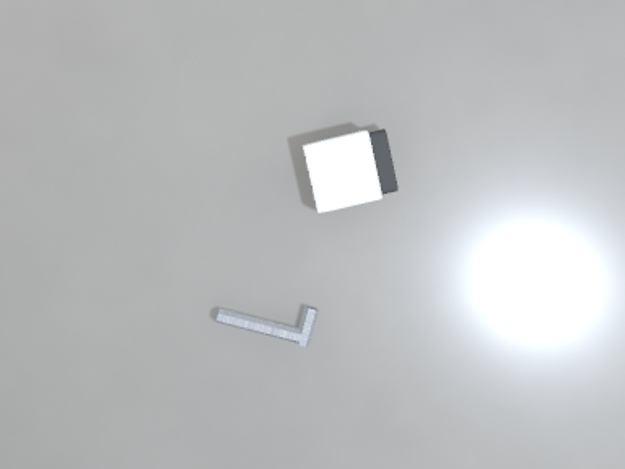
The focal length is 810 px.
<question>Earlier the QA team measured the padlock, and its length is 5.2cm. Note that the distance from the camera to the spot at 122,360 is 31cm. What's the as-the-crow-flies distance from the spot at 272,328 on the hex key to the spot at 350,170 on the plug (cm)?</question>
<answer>about 6.6 cm</answer>
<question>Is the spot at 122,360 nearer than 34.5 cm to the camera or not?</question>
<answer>yep</answer>
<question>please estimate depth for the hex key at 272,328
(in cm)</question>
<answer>about 30.7 cm</answer>
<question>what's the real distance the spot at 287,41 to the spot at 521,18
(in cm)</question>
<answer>about 8.6 cm</answer>
